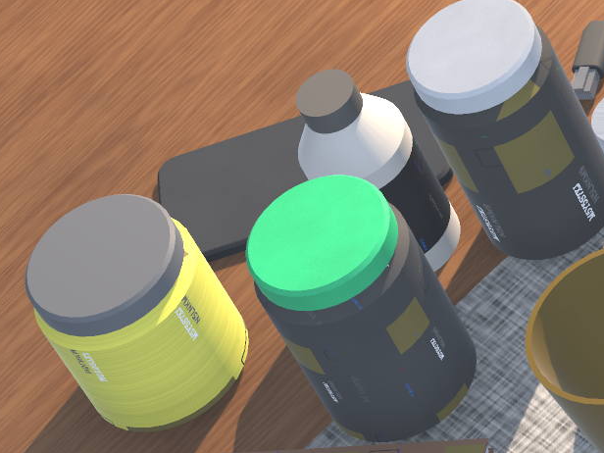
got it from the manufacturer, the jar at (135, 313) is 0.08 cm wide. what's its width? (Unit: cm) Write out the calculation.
0.08 cm can't be right, so I'll go by the picture.
Distance from the camera ≈ 191.0 cm
Edge pixels: (63, 361), (208, 264)
Size in pixels = √((208 - 63)² + (361 - 264)²) = 174 px
Focal length ≈ 3910 px
Physical size = distance from the camera · size in pixels / focal length = 191.0 · 174 / 3910 = 8.5 cm
